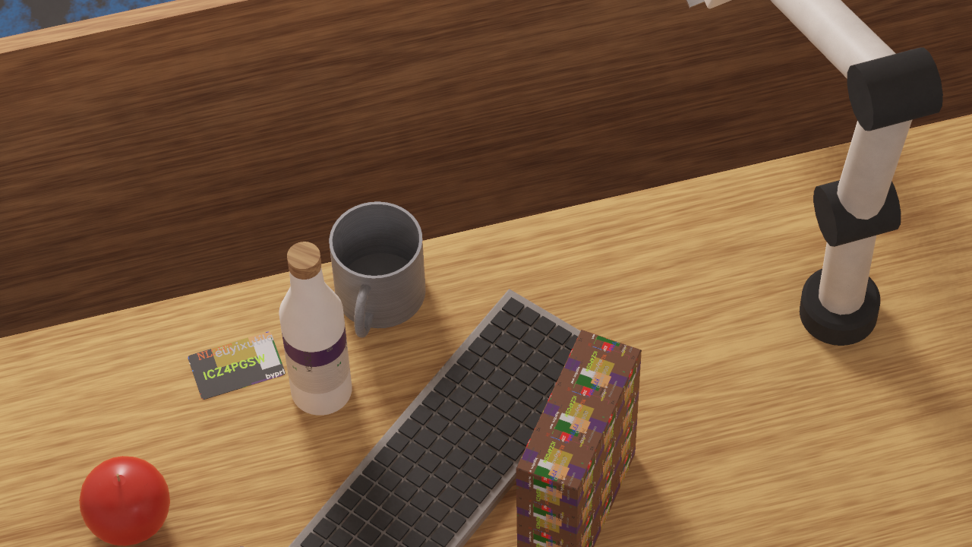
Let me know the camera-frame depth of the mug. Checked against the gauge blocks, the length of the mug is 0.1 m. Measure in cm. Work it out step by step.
Actual span = 10.0 cm, as given
Opposite edges: (371, 202), (386, 328)
Apparent span = √((386 − 371)² + (328 − 202)²) = 127 px
Focal length ≈ 2570 px
Depth = focal length × actual span / apparent span = 2570 × 10.0 / 127 = 202.4 cm
